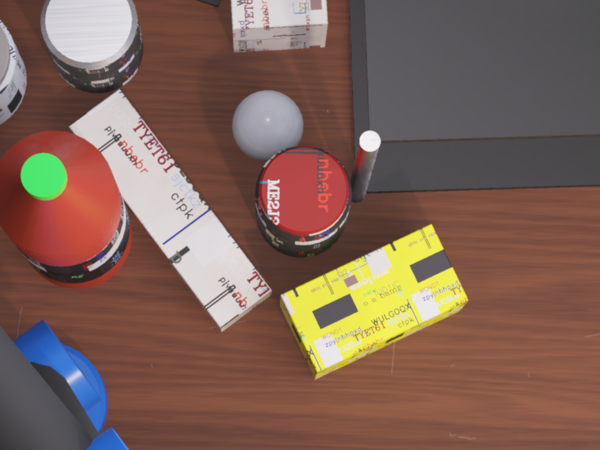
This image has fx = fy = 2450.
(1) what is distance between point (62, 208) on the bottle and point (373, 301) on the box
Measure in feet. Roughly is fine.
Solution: 1 foot.
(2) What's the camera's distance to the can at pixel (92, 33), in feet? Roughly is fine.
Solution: 6 feet.
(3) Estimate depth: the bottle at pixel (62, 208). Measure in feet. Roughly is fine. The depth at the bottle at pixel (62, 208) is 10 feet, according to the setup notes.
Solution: 10 feet.
